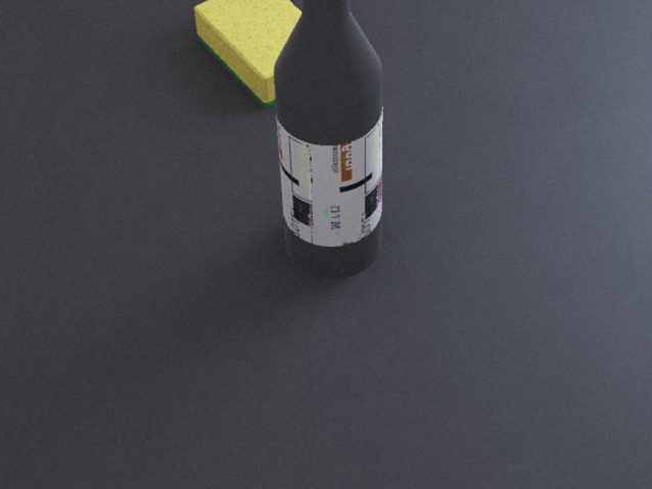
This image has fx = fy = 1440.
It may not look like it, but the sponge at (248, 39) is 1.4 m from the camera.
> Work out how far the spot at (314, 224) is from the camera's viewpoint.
1.209 m.
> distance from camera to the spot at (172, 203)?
It's 1.324 m away.
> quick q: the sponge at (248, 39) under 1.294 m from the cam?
No.
